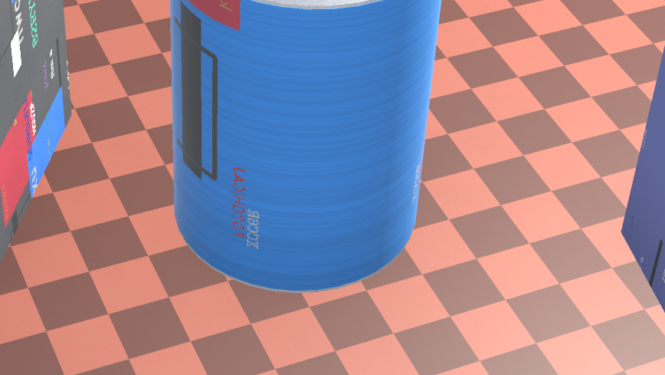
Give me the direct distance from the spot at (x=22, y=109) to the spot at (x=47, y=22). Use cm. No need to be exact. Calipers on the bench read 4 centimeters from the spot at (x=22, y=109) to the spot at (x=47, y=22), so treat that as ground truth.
4 centimeters.
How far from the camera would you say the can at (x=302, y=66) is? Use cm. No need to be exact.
57 centimeters.
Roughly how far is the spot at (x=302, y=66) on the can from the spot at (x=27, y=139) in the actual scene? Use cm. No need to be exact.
15 centimeters.
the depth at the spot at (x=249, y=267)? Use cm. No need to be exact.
64 centimeters.
